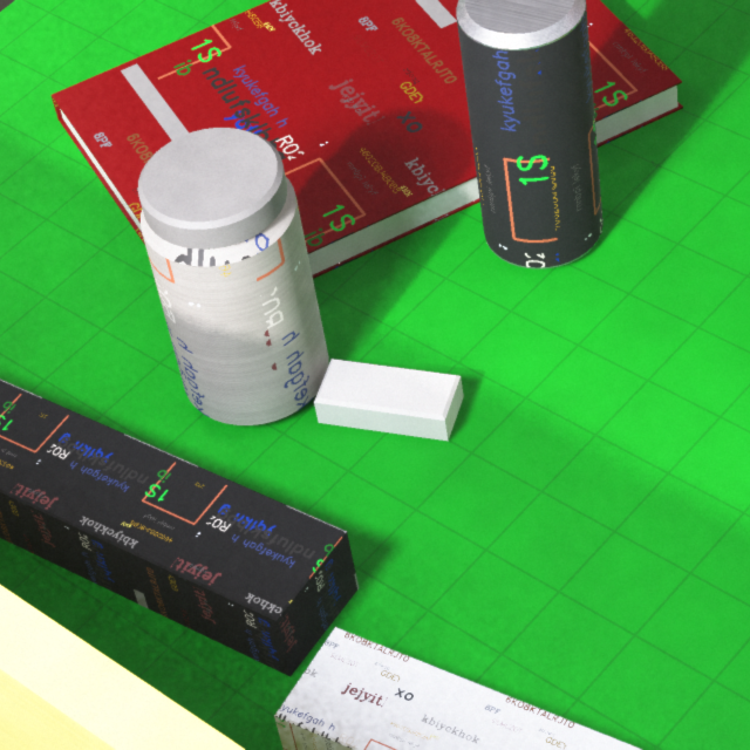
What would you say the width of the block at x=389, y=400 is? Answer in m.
0.028 metres
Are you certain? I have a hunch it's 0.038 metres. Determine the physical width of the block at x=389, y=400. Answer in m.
0.028 metres
